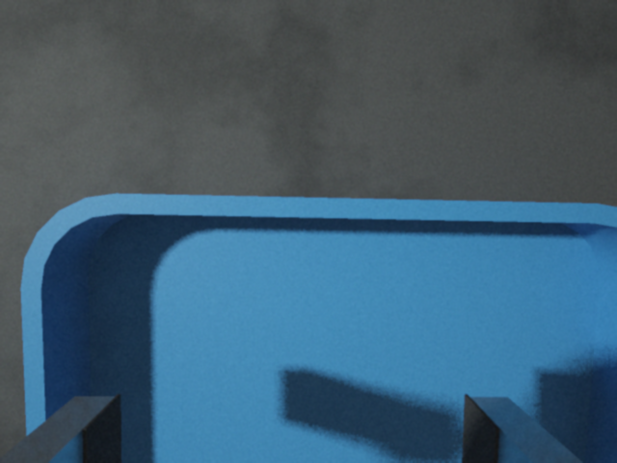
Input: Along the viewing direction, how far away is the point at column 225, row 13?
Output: approx. 15.2cm
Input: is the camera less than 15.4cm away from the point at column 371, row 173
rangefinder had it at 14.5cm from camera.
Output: yes
